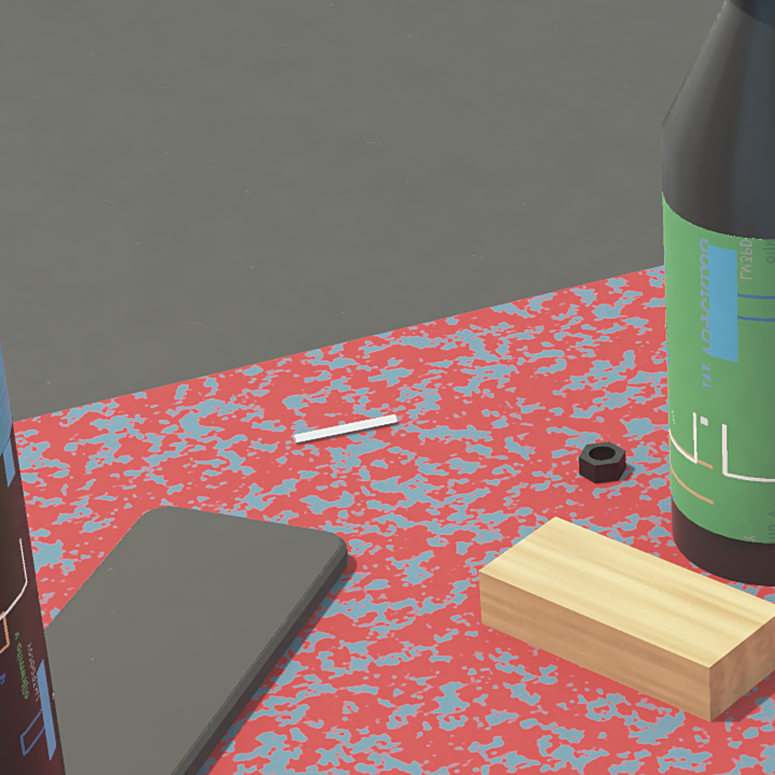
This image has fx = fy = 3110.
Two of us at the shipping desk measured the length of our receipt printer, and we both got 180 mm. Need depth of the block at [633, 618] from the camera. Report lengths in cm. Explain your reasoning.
Actual size ~ 8.6 cm
Edge pixels: (491, 562), (768, 673)
Size in the image = sqrt((768 - 491)**2 + (673 - 562)**2) = 298 px
Depth = focal length * actual size / size in the image = 3110 * 8.6 / 298 = 89.8 cm
